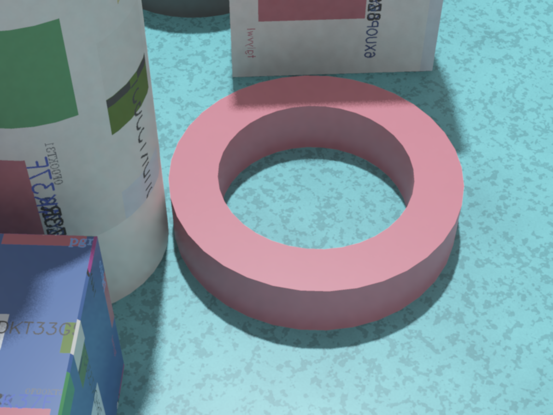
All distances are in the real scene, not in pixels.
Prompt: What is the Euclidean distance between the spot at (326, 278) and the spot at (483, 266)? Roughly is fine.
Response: Looks like 0.07 meters.

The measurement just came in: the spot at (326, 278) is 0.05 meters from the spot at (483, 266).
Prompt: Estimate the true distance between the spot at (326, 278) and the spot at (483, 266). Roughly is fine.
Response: Straight line: 0.05 meters.

